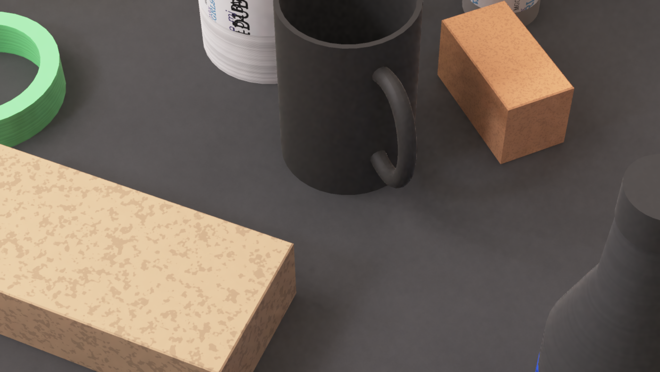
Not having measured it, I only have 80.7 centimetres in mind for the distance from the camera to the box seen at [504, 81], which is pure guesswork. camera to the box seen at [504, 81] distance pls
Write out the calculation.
Physical span ≈ 6.2 cm
Opposite edges: (462, 109), (544, 51)
Span in pixels = sqrt((544 - 462)^2 + (109 - 51)^2) = 100 px
Focal length ≈ 1270 px
Depth = focal length * physical span / span in pixels = 1270 * 6.2 / 100 = 78.7 cm
